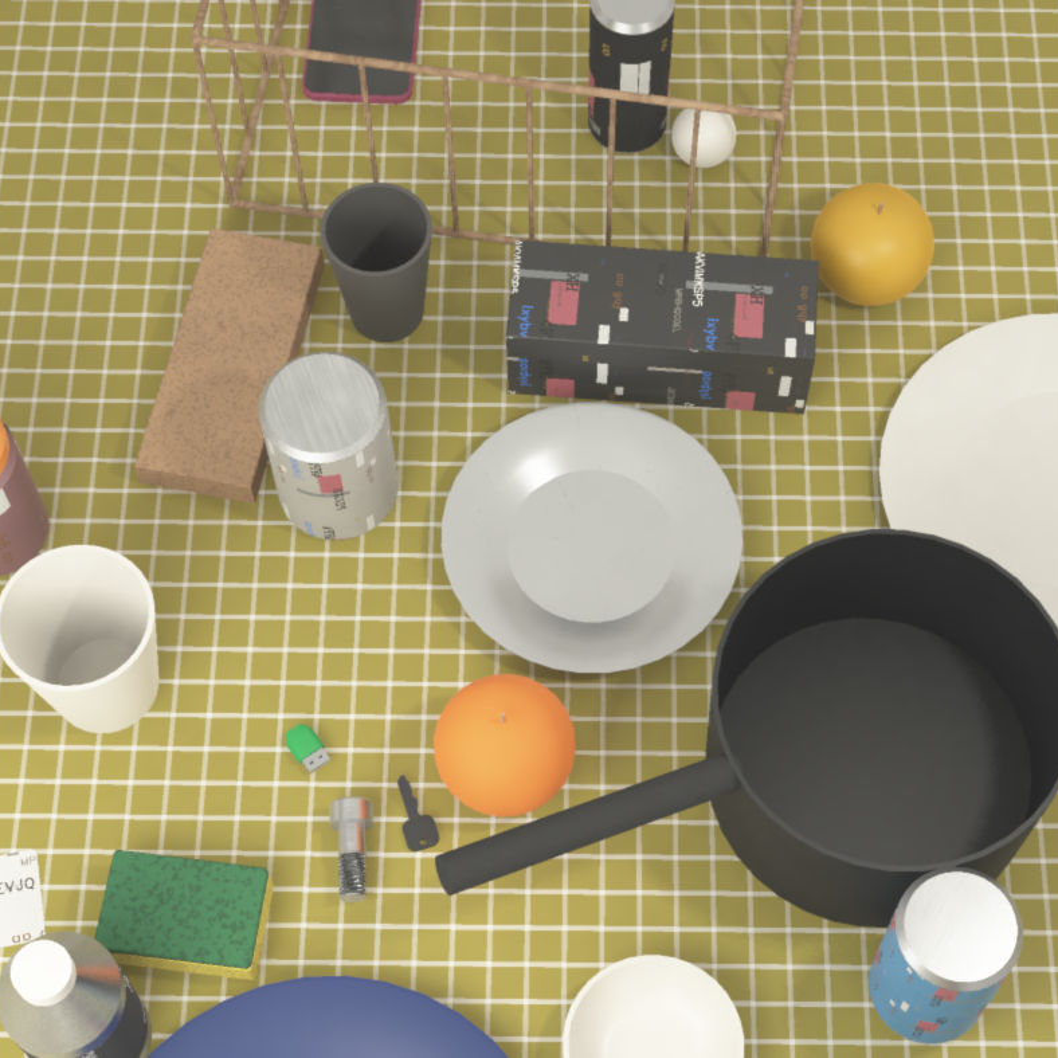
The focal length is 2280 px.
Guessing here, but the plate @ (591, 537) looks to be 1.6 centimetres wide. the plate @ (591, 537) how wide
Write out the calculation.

Depth ≈ 138.3 cm
Edges: (442, 537), (741, 537)
Size in pixels = 741 - 442 = 299 px
Real size = depth · size in pixels / focal length = 138.3 · 299 / 2280 = 18.1 cm
